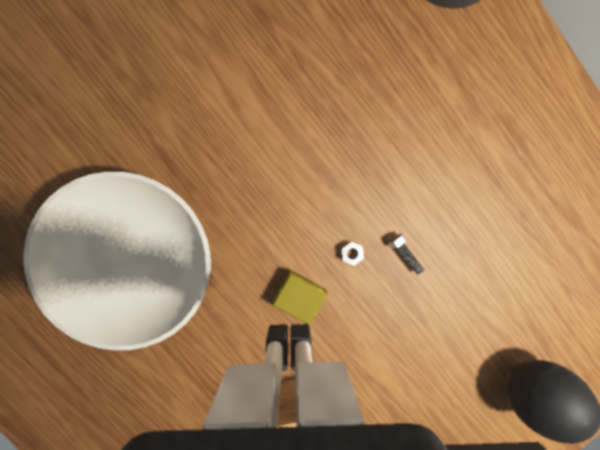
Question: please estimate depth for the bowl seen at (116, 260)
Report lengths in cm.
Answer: 22.3

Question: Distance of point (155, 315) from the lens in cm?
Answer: 22.1

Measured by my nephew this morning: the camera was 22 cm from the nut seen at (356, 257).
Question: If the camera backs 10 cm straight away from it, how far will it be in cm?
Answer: 32

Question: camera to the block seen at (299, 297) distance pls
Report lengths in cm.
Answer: 21

